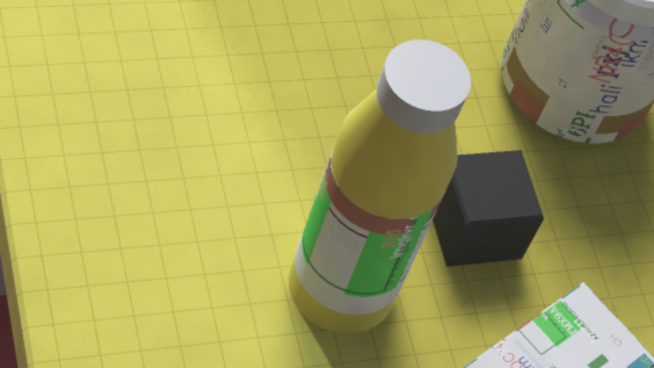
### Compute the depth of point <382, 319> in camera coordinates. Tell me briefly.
It's 28.5 inches away.

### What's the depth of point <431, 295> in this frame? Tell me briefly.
The depth is 29 inches.

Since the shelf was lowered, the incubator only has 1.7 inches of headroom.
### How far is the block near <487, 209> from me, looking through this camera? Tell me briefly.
The depth is 28.5 inches.

